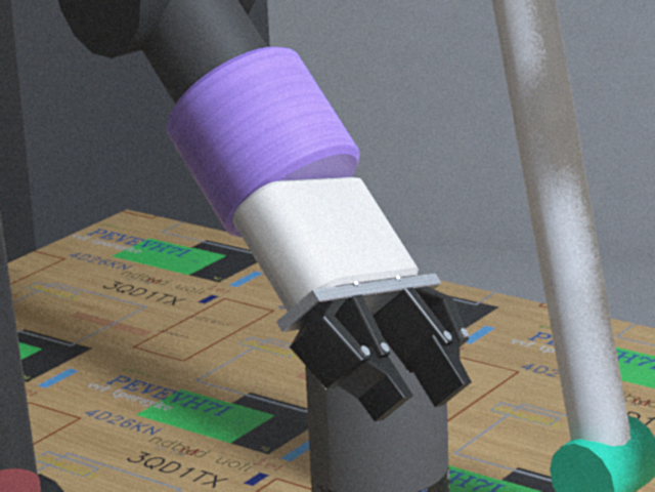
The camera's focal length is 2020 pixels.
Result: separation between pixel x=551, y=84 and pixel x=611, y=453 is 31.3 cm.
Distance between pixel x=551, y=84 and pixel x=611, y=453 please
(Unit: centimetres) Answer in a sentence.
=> The answer is 31.3 cm.
